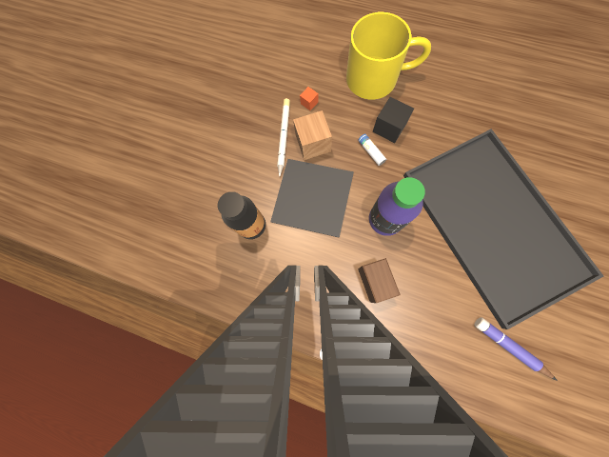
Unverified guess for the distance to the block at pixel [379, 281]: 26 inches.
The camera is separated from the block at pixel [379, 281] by 13 inches.
